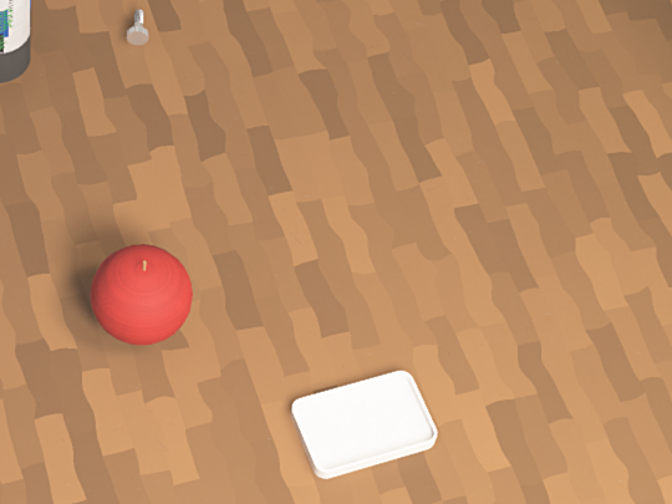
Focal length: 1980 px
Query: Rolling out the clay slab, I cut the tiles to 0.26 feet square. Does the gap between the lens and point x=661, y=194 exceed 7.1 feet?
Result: no
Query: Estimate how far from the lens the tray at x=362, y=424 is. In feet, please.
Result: roughly 5.1 feet
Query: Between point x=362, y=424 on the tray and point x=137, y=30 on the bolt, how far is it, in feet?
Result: roughly 1.4 feet
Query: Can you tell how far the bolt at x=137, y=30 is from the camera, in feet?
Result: roughly 5.7 feet
